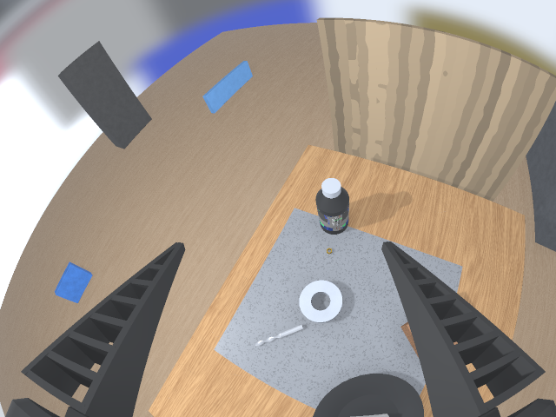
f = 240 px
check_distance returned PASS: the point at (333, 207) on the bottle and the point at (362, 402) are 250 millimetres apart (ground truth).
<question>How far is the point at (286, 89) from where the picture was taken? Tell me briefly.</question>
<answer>The depth is 1852 millimetres.</answer>
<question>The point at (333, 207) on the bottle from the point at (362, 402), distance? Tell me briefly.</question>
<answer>250 millimetres, going by the figure you gave.</answer>
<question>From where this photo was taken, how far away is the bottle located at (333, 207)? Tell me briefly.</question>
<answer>It's 287 millimetres away.</answer>
